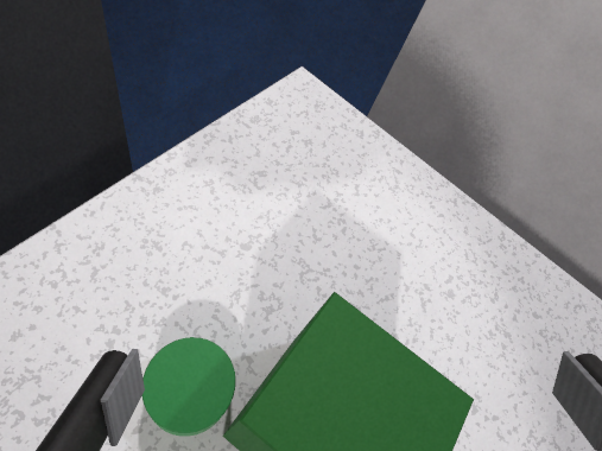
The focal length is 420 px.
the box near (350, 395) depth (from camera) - 0.158 m
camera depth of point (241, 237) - 0.276 m
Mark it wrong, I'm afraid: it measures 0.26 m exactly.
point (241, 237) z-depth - 0.26 m
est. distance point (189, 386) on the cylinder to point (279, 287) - 0.078 m
